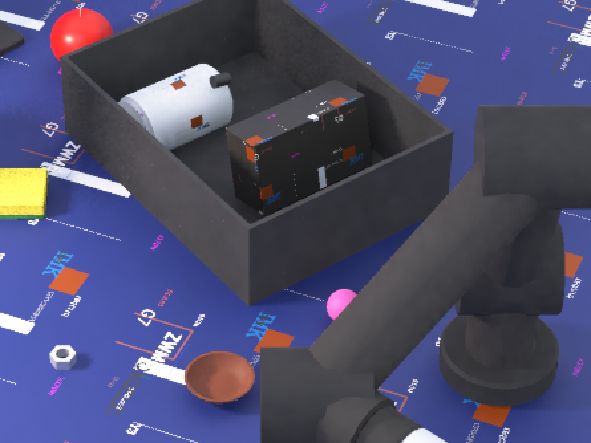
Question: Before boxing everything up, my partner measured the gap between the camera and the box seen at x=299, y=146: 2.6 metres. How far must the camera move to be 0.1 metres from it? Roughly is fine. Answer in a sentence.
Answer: Going by the figure you gave, it's 2.5 metres.

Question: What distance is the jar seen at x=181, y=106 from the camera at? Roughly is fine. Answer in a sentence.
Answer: The z-distance from the camera to the jar seen at x=181, y=106 is 2.7 metres.

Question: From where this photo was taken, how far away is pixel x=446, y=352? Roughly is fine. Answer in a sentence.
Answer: Measured from the camera, pixel x=446, y=352 is 2.4 metres away.

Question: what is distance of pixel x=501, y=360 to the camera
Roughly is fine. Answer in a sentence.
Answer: The camera is separated from pixel x=501, y=360 by 2.4 metres.

